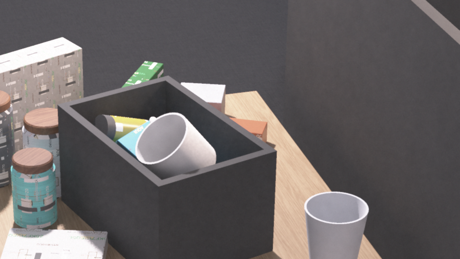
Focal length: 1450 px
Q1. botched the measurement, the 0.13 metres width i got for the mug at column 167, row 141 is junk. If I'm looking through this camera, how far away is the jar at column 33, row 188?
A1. 2.19 metres.

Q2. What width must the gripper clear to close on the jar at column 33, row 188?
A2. 0.07 metres.

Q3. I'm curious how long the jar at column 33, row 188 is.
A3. 0.12 metres.

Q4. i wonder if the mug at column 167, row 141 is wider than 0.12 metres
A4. No.

